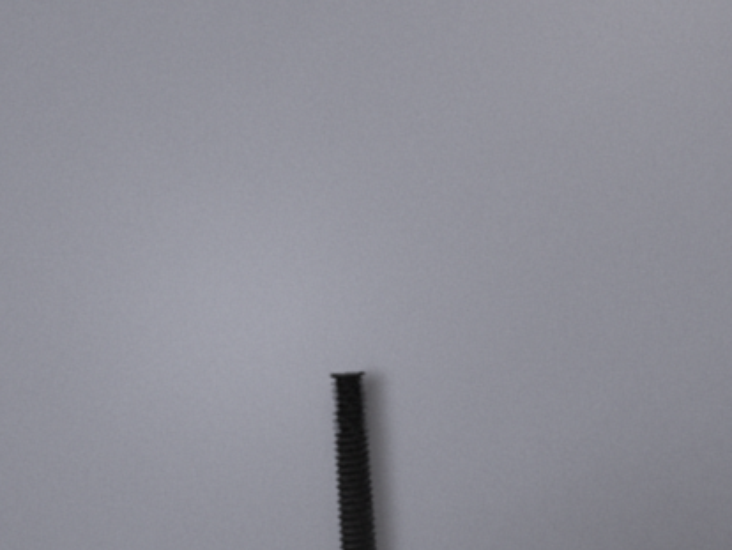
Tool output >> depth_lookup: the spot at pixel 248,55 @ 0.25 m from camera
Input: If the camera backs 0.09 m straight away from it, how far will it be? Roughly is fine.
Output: 0.34 m
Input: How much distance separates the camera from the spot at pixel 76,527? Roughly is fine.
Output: 0.25 m
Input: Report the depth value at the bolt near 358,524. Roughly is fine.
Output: 0.21 m
